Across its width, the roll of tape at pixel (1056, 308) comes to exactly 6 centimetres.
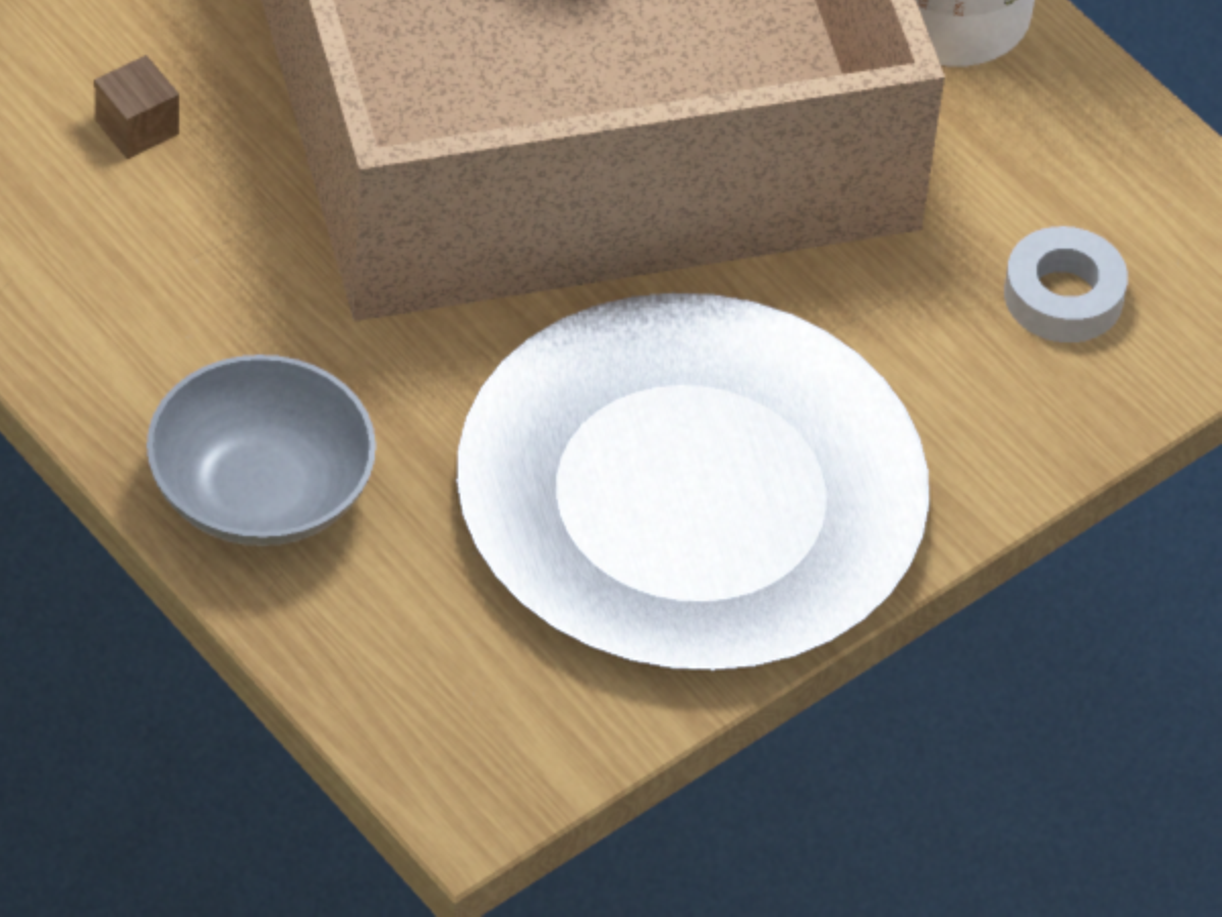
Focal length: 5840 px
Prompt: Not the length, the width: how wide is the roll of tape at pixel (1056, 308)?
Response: The answer is 6 centimetres.

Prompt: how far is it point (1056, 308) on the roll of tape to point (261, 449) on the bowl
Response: I get 42 centimetres.

